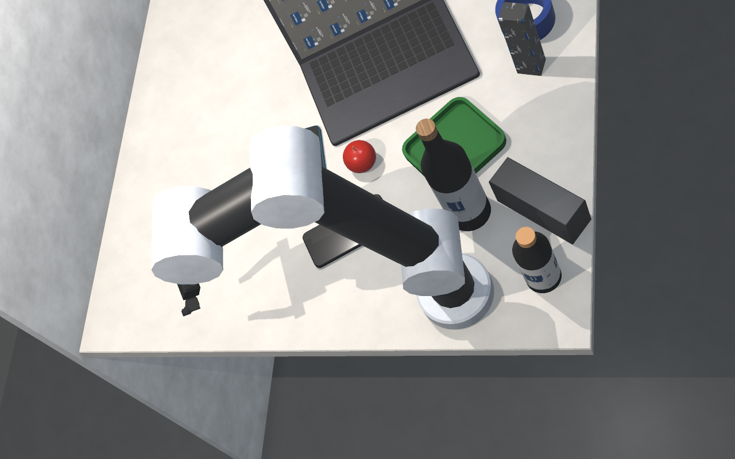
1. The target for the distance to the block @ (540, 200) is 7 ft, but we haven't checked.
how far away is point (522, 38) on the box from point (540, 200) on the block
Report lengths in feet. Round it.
1 ft
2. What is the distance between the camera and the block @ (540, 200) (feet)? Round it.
6 ft
